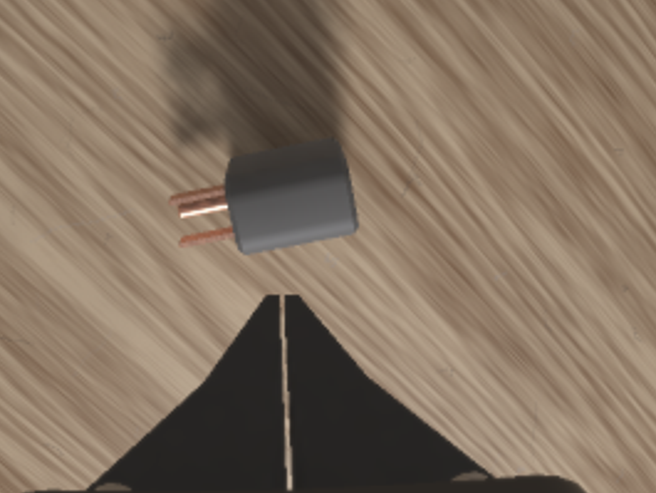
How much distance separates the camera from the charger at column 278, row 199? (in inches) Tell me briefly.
About 8.3 inches.
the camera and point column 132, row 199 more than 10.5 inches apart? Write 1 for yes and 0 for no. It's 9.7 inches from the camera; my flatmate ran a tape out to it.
0
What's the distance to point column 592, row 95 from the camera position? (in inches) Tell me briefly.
9.7 inches.
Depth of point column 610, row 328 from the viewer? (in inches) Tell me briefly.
The camera is 10.7 inches from point column 610, row 328.
